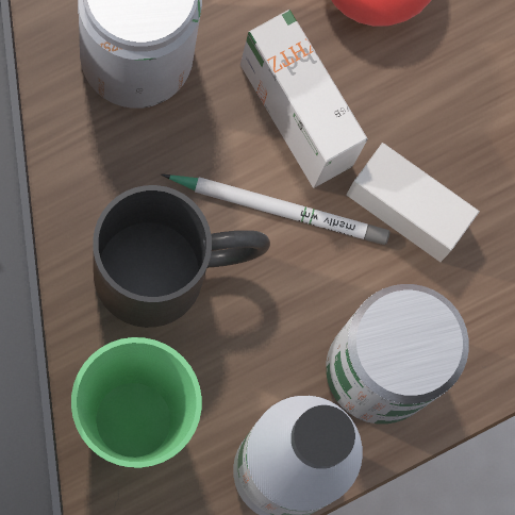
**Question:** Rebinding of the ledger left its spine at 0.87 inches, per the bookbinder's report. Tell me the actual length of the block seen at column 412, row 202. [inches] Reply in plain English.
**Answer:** The overall length of the block seen at column 412, row 202 works out to 2.7 inches.

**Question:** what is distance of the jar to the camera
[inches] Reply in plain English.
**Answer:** The camera depth at the jar is 45.8 inches.

